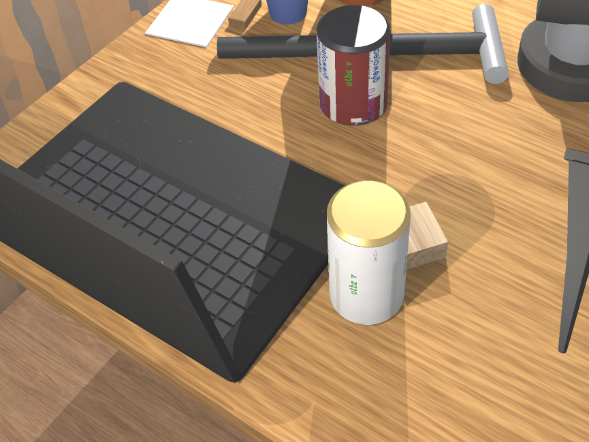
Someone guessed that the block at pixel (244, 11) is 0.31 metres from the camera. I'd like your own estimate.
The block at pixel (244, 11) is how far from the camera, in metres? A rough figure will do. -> 1
